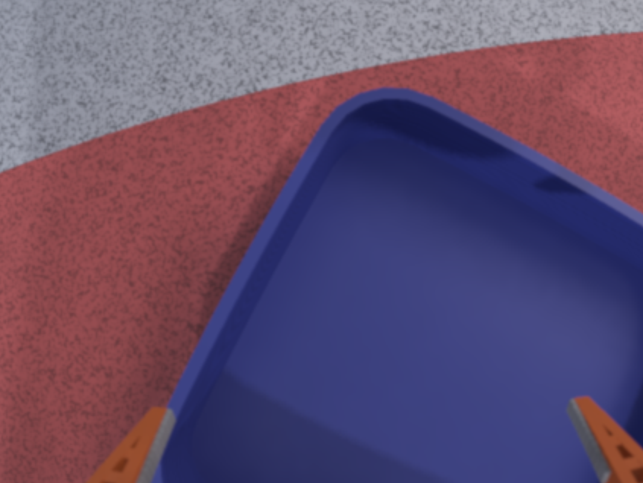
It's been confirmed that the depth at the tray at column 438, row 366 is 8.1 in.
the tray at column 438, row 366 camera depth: 8.1 in
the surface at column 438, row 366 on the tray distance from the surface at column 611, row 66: 7.9 in
